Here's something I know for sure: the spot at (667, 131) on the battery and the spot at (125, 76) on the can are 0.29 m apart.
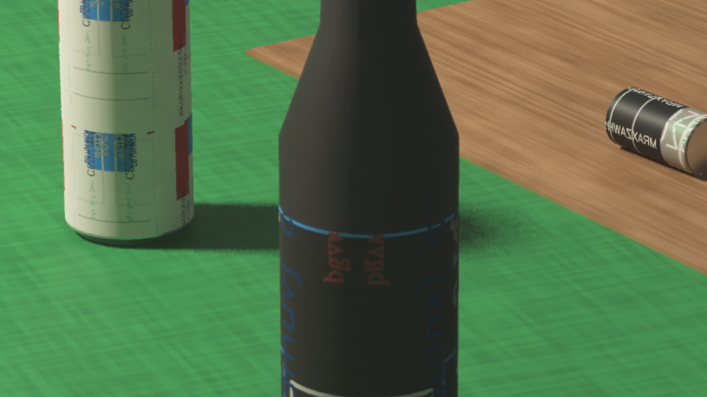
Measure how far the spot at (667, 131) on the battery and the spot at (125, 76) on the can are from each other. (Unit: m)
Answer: 0.29
